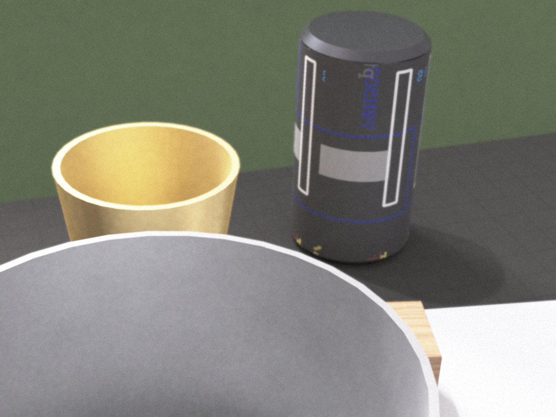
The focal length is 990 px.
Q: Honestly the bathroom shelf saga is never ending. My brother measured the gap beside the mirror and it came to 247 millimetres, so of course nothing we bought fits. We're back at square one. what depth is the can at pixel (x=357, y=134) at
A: 487 millimetres
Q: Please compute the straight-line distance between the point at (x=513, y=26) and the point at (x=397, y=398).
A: 659 millimetres
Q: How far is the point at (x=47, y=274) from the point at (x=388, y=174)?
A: 203 millimetres
